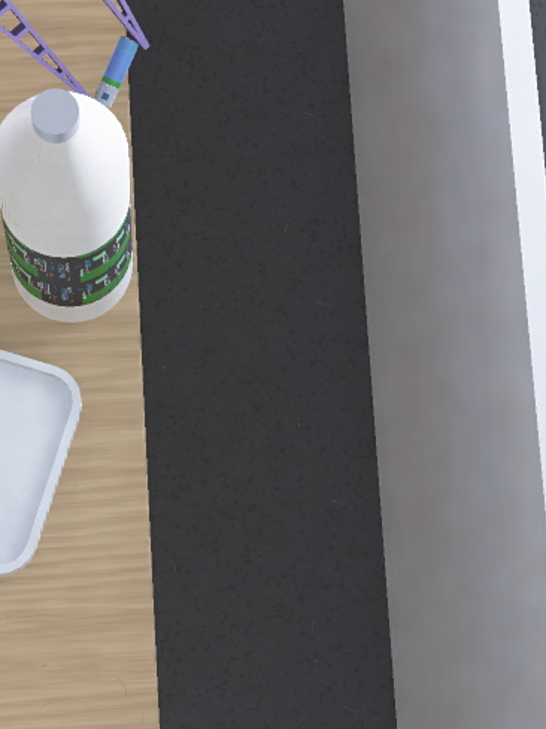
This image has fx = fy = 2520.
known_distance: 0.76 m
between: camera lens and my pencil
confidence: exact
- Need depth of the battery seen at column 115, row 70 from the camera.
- 1.77 m
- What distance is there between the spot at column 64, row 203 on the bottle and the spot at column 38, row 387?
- 0.25 m
